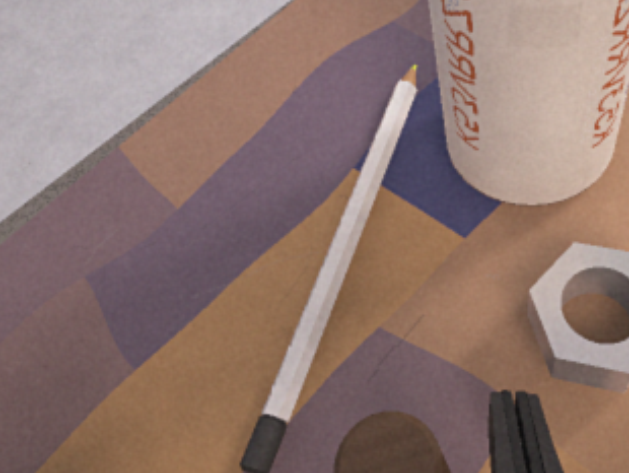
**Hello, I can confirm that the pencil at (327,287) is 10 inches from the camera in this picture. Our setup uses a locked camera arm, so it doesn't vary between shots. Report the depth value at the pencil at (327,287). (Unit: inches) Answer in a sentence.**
The pencil at (327,287) sits 10 inches from the camera.

